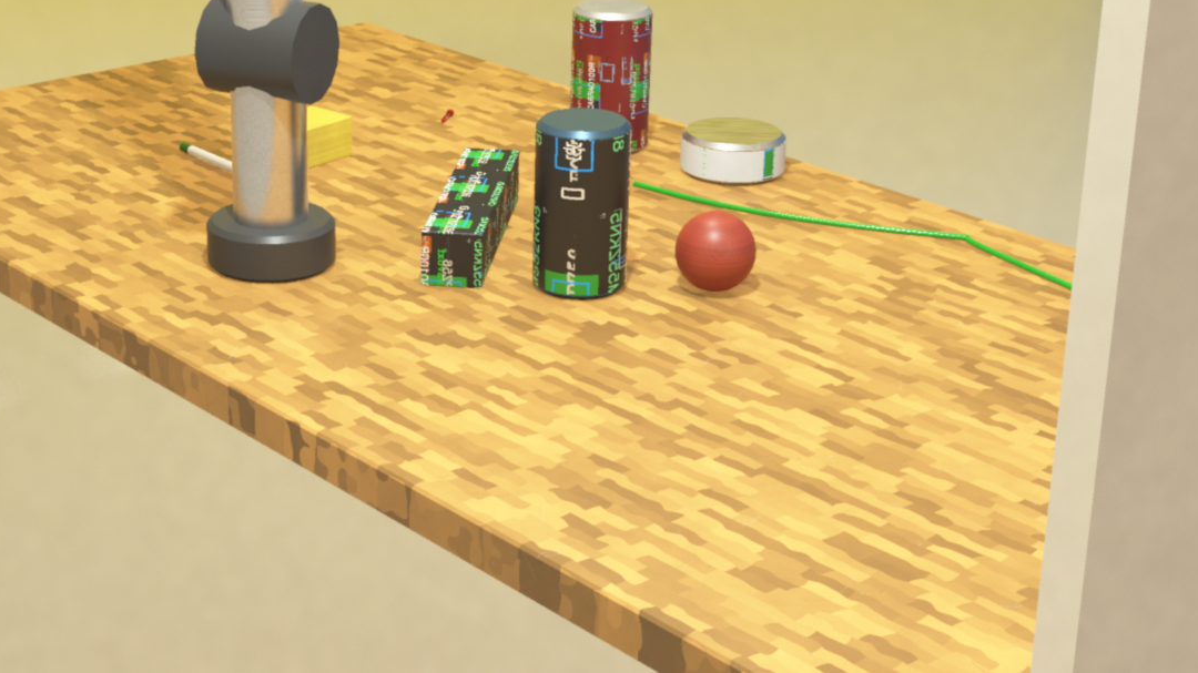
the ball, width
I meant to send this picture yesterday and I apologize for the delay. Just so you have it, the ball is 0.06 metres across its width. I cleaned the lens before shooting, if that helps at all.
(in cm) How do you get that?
True span = 6.0 cm (from the question)
So the width is 6.0 cm.
